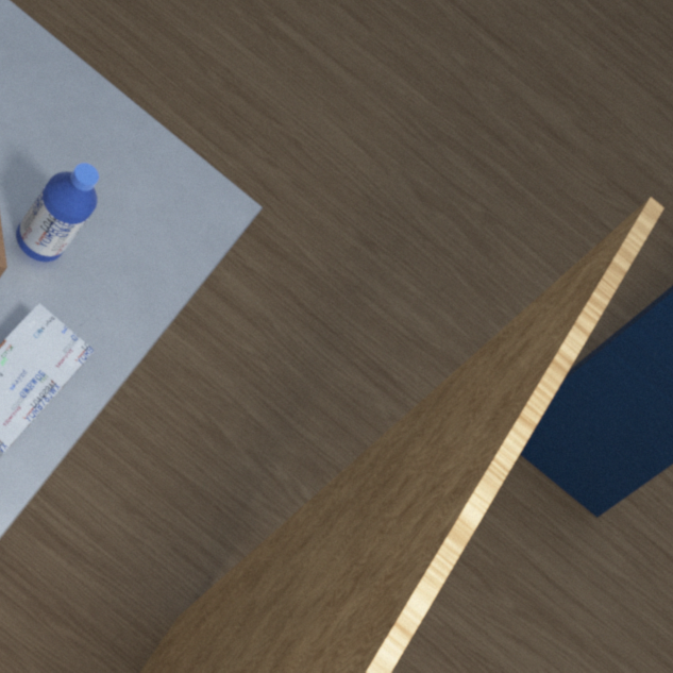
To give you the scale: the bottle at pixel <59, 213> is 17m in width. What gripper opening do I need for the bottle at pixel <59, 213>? I think there's been a mix-up: it looks like 0.06m, not 17m.
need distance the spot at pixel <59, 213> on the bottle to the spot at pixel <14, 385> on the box 0.21m
